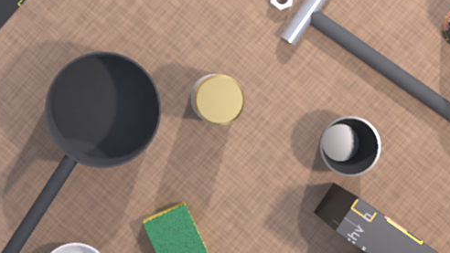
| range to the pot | 1.5 m |
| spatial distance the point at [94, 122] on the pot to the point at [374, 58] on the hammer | 0.44 m |
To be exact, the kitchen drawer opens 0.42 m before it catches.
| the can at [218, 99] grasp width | 0.08 m |
